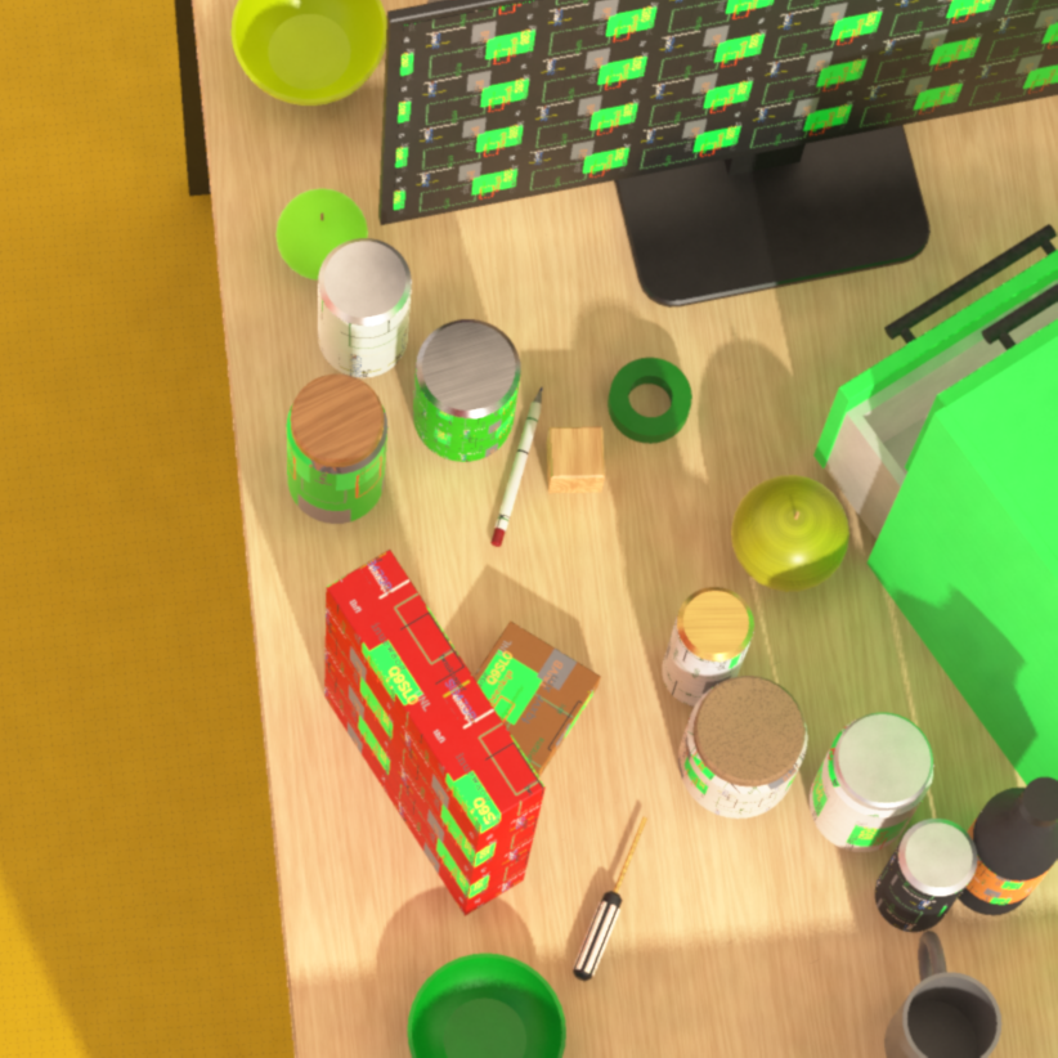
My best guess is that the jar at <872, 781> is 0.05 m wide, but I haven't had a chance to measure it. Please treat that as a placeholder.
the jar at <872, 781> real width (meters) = 0.07
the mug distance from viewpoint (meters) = 2.9
